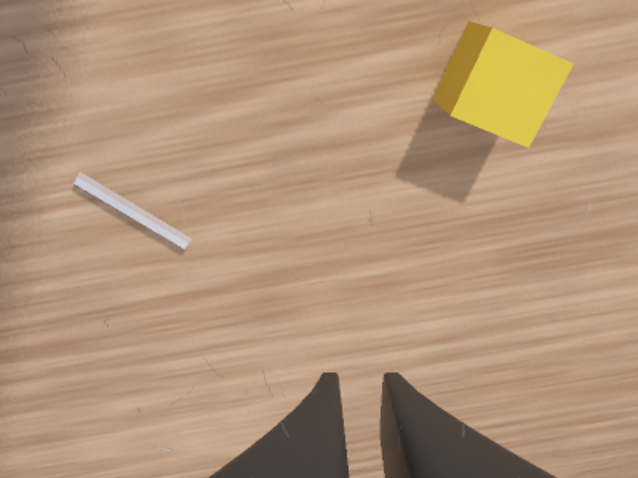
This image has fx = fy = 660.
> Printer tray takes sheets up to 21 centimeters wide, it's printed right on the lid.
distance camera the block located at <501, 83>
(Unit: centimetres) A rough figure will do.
The block located at <501, 83> has a depth from the camera of 18 centimeters.
